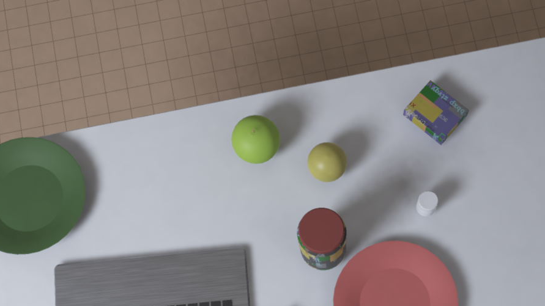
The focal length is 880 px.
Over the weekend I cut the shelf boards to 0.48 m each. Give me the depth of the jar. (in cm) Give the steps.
Physical size: about 7.2 cm
Edges: (298, 239), (345, 239)
Size in pixels = 345 - 298 = 47 px
Distance from the camera = focal length * physical size / size in pixels = 880 * 7.2 / 47 = 134.8 cm
